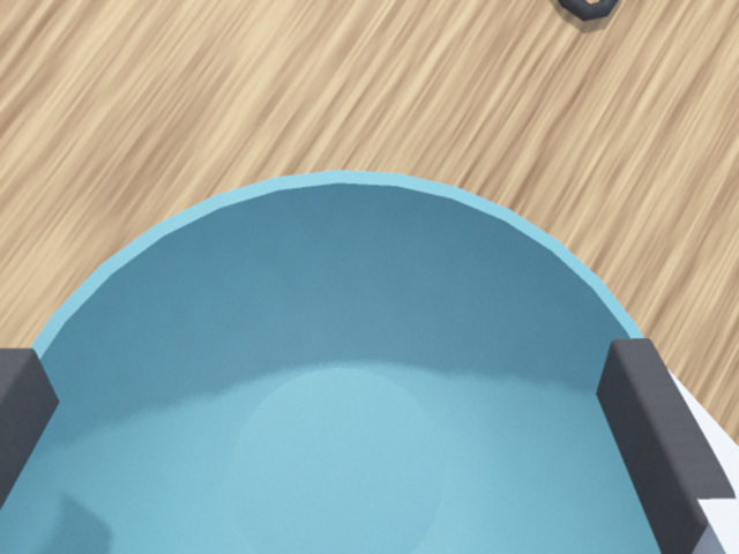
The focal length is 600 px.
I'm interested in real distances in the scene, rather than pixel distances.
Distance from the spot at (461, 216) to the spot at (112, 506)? 117 millimetres
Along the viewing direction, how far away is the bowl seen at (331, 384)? 182 millimetres
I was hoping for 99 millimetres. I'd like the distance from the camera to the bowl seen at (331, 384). 182 millimetres
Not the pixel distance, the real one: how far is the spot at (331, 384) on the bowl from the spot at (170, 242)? 71 millimetres
